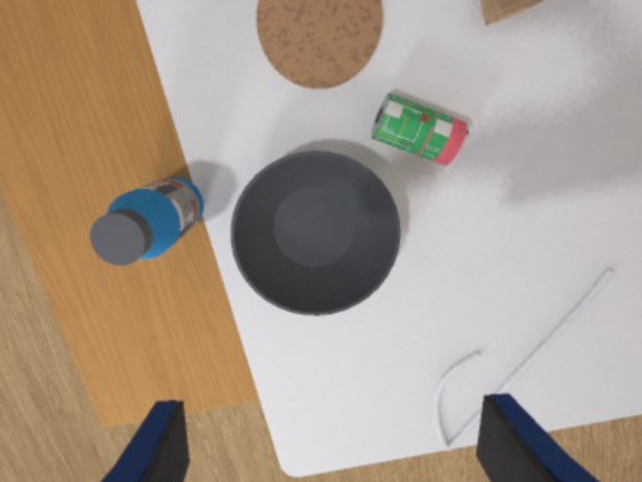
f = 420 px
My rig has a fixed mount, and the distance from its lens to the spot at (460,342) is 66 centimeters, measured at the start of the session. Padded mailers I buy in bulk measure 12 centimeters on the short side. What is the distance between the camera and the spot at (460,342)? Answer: 66 centimeters.
